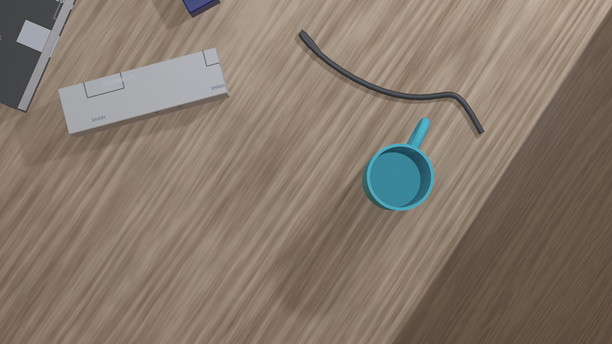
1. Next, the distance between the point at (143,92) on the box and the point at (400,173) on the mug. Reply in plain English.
About 28.8 cm, straight-line.
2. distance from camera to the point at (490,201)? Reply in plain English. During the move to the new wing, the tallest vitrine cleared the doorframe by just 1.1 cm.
Around 163.6 cm.
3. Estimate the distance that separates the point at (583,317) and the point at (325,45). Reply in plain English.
The distance is about 93 cm.
